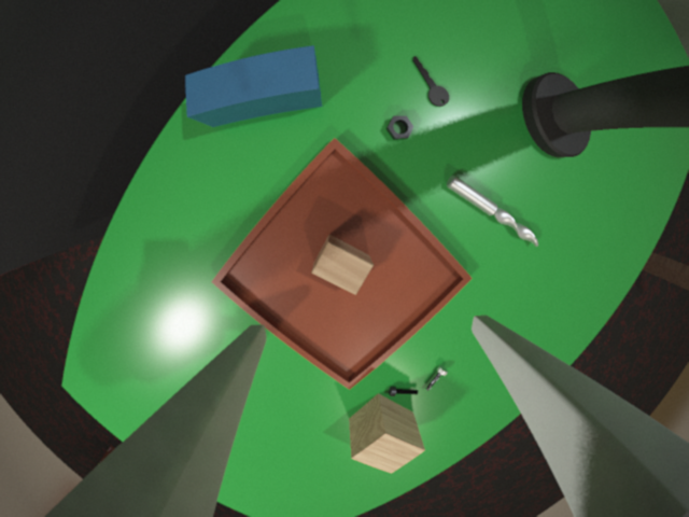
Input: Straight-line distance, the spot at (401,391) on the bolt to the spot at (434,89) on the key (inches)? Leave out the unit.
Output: 11.8
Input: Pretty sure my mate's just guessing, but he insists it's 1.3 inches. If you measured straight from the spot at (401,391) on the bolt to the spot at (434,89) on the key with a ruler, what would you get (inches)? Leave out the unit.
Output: 11.8
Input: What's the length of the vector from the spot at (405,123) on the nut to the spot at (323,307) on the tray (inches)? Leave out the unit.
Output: 7
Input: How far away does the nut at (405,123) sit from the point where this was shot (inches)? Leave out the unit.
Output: 8.7
